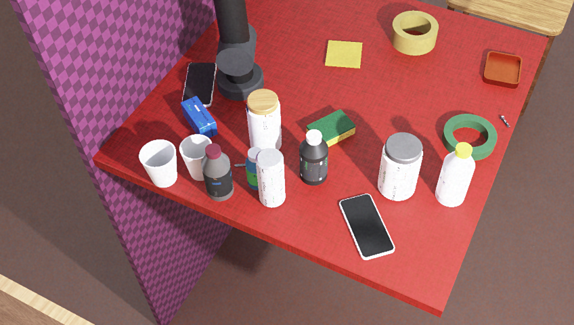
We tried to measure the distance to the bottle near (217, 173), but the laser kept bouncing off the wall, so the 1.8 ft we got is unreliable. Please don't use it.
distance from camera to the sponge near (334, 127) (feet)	4.5
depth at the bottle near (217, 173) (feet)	4
